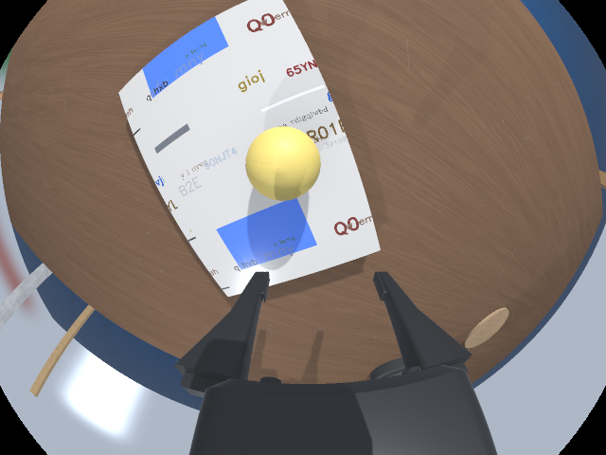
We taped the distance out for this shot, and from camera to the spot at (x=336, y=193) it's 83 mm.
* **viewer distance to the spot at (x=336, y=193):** 83 mm
